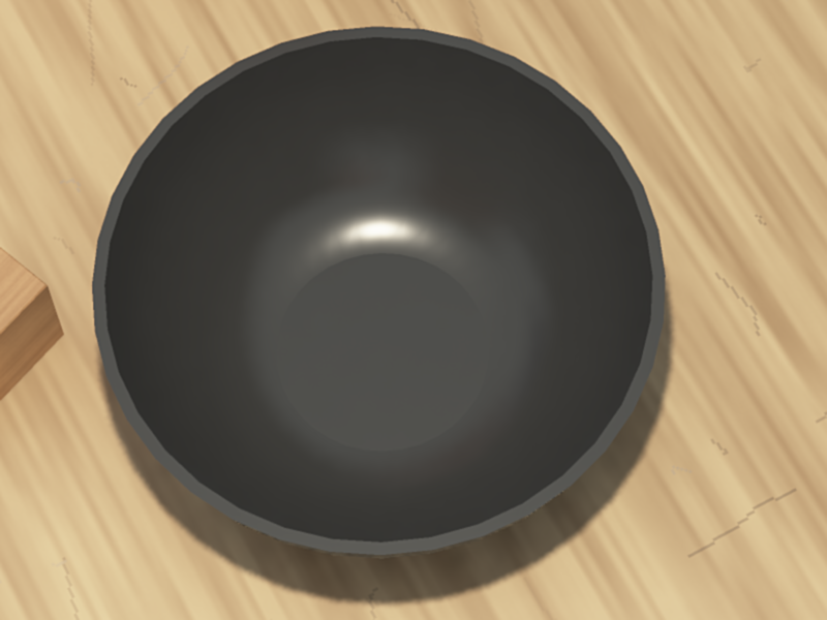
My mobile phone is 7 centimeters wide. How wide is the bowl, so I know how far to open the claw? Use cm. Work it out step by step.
Depth ≈ 65.8 cm
Edge pixels: (182, 485), (572, 96)
Size in the image = sqrt((572 - 182)^2 + (485 - 96)^2) = 551 px
Focal length ≈ 2810 px
True size = depth * size in the image / focal length = 65.8 * 551 / 2810 = 12.9 cm
